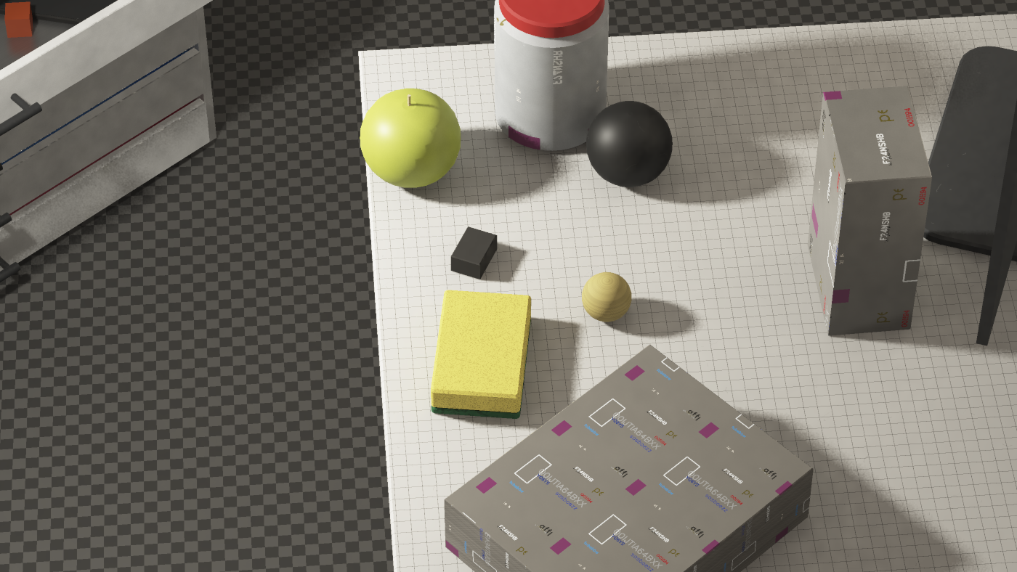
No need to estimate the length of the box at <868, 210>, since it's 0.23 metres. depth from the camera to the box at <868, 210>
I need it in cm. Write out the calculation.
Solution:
True size = 23.0 cm, as given
Opposite edges: (857, 332), (882, 88)
Size in the image = √((882 − 857)² + (332 − 88)²) = 245 px
Focal length ≈ 3160 px
Distance = focal length × true size ÷ size in the image = 3160 × 23.0 ÷ 245 = 296.7 cm
